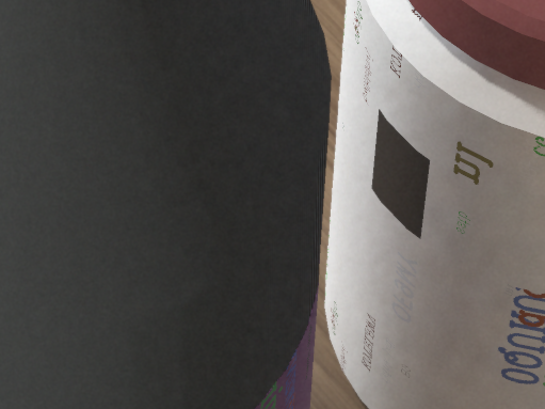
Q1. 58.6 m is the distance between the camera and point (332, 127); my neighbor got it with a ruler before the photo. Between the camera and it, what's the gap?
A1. It looks closer to 58.6cm, so I'd double-check that 58.6 m.

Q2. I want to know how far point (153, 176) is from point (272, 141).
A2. 1.9cm

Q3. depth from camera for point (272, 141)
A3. 33.9cm

